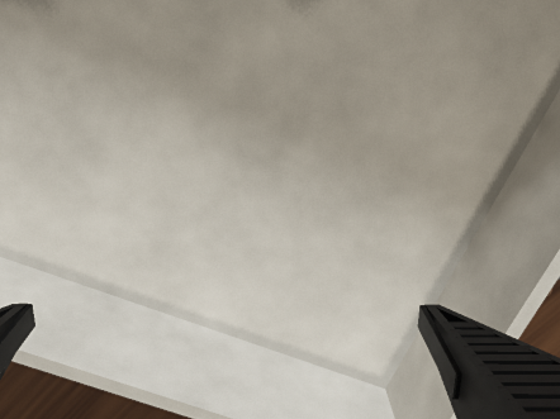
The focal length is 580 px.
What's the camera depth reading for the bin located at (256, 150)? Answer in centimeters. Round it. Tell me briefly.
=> The depth of the bin located at (256, 150) is 34 centimeters.
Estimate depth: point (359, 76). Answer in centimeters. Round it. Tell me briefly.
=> Along the camera's viewing axis, point (359, 76) is 33 centimeters out.
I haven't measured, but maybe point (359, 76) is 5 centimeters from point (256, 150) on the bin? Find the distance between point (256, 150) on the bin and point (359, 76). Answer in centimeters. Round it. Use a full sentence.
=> A string stretched from point (256, 150) on the bin to point (359, 76) would measure 7 centimeters.
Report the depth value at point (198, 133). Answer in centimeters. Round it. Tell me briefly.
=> Point (198, 133) sits 34 centimeters from the camera.
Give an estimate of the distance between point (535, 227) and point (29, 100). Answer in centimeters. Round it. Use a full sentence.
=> Taking depth into account, point (535, 227) and point (29, 100) are 28 centimeters apart.
